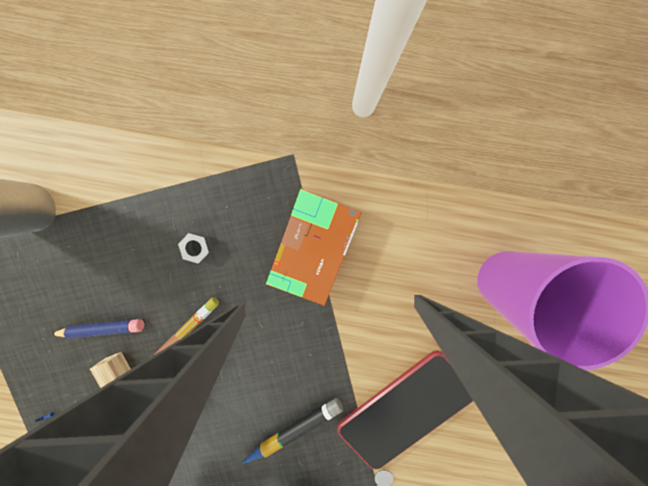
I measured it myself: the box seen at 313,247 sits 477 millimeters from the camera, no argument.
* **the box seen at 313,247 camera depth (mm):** 477
